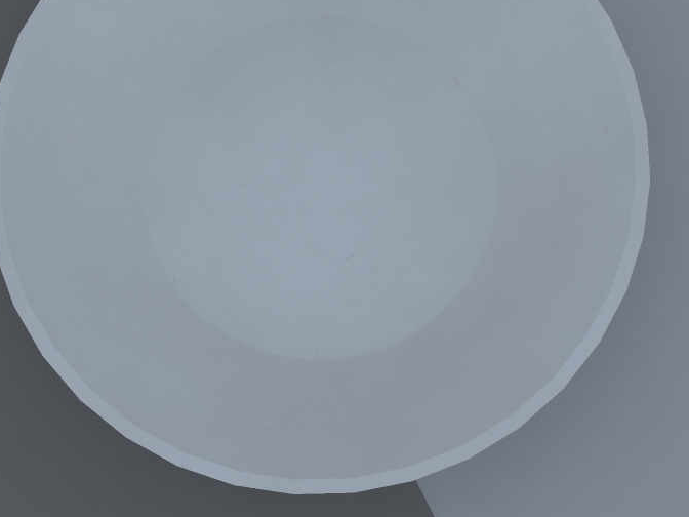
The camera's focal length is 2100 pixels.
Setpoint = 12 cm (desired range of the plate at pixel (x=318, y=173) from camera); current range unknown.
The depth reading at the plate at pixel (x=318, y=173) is 46 cm.
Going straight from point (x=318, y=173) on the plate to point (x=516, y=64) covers 5 cm.
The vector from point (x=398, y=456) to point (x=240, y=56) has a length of 10 cm.
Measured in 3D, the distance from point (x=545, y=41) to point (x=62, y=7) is 11 cm.
